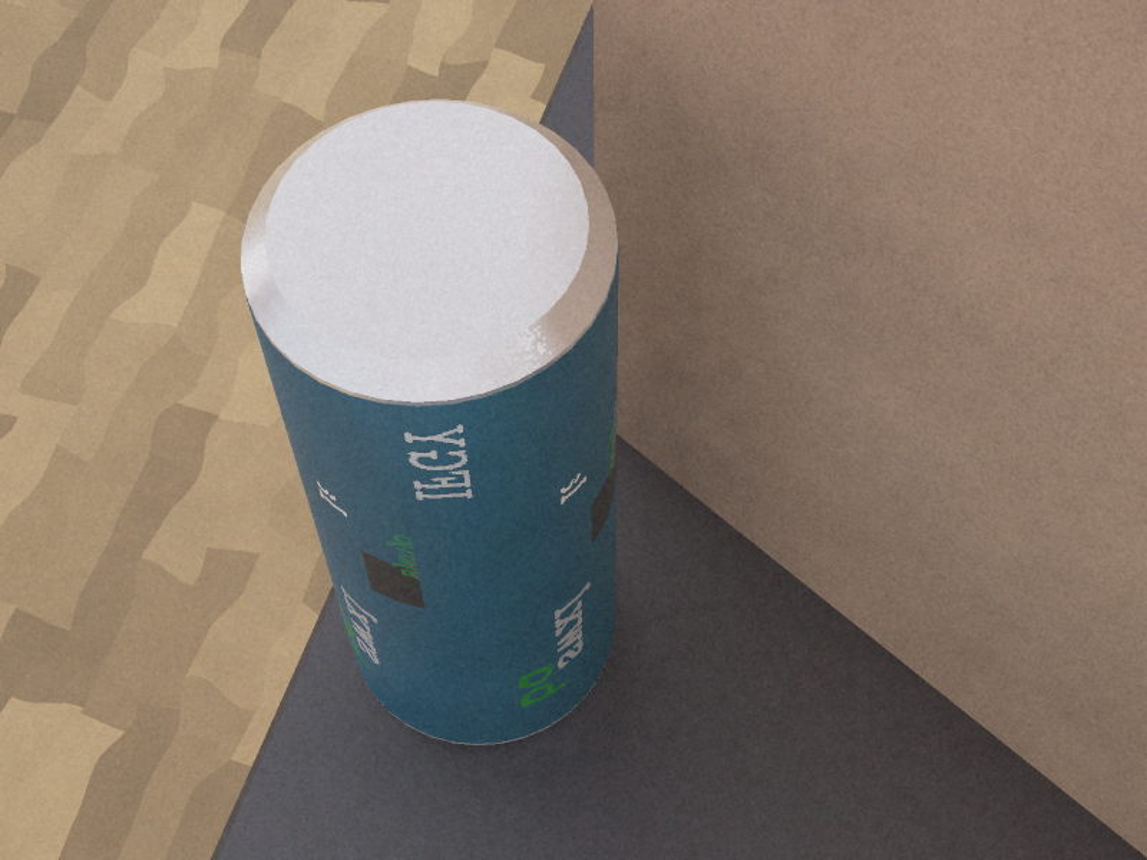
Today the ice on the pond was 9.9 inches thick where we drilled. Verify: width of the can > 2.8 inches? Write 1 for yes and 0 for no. 0
